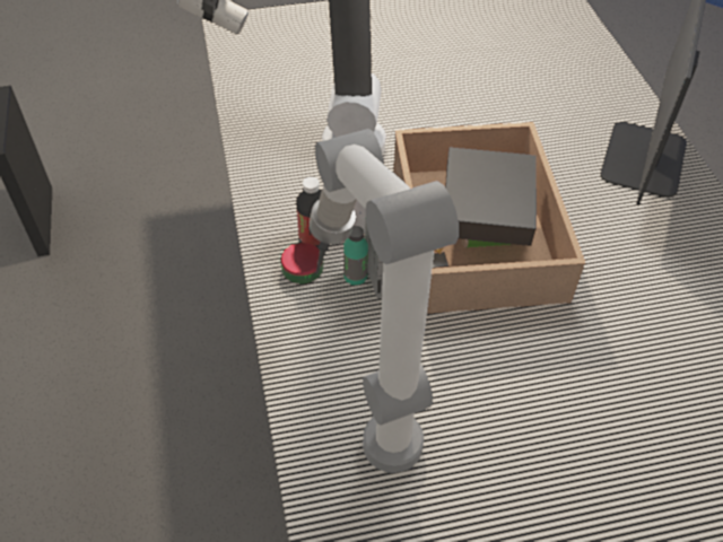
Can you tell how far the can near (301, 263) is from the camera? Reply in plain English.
Somewhere near 154.2 centimetres.
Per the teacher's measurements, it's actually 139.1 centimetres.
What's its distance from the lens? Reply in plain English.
I'll go with the given 139.1 centimetres.
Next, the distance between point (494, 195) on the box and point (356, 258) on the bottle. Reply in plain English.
It comes to 26.6 centimetres.
